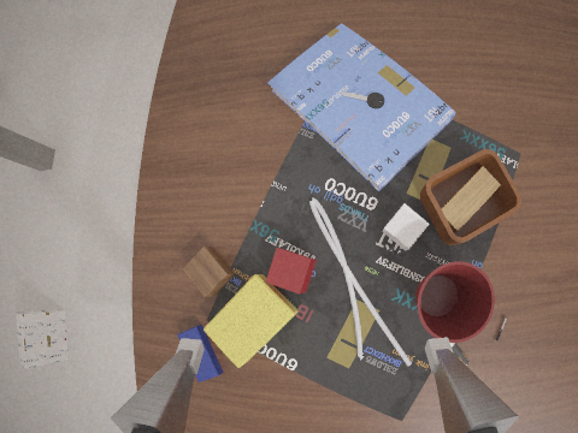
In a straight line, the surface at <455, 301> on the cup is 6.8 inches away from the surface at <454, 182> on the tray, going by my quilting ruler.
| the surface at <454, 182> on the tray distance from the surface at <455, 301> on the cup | 6.8 inches |
